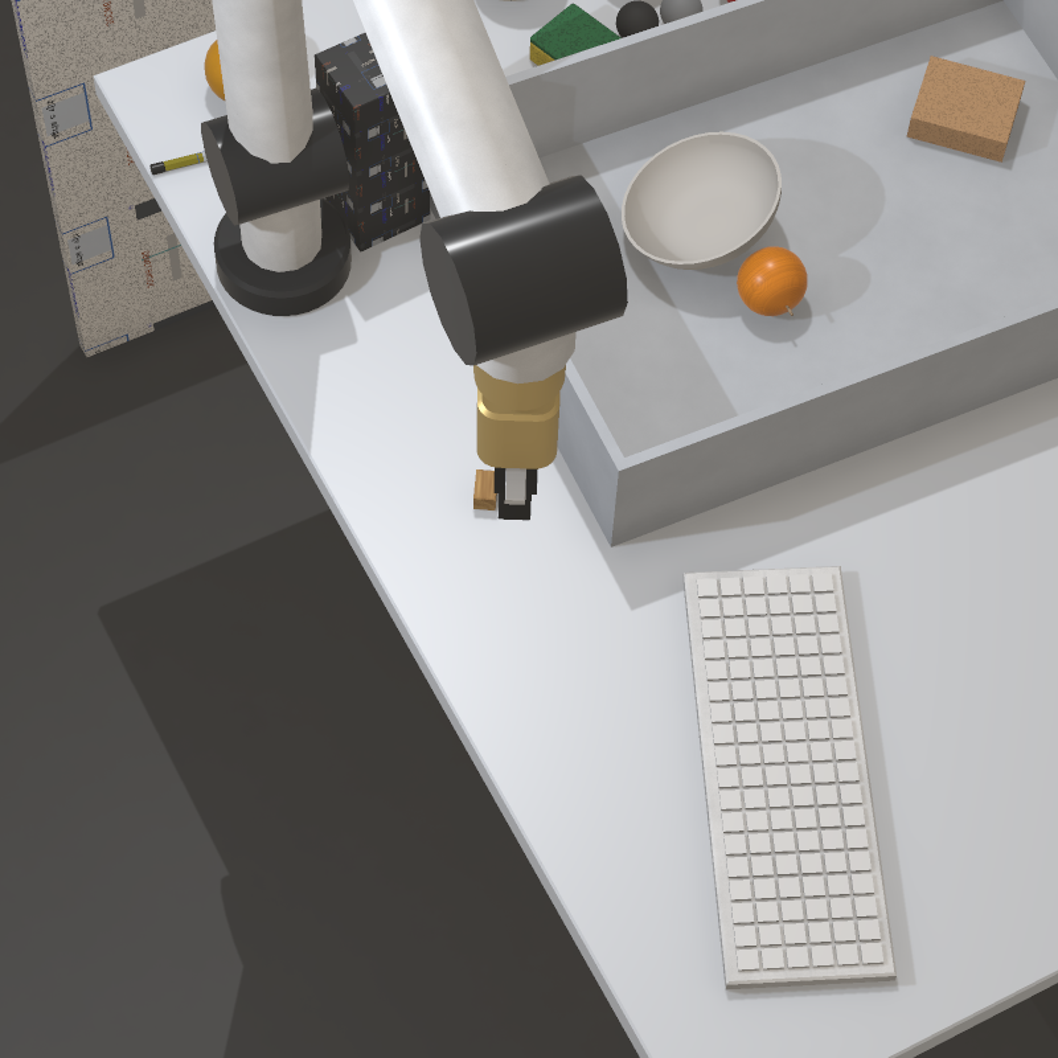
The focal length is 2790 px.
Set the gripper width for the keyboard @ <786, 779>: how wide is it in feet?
About 0.4 feet
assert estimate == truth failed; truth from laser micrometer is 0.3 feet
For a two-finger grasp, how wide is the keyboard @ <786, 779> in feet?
0.3 feet
